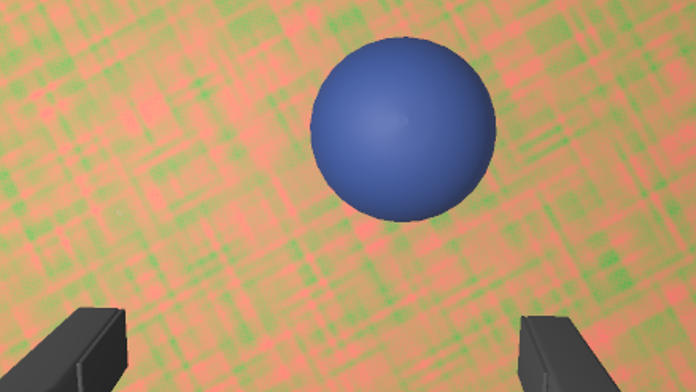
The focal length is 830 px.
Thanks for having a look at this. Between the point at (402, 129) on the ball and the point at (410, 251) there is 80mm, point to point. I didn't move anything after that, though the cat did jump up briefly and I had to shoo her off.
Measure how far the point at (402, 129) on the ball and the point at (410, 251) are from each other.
80mm
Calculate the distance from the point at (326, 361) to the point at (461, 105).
124mm
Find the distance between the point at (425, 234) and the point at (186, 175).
100mm
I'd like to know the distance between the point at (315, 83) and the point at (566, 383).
231mm
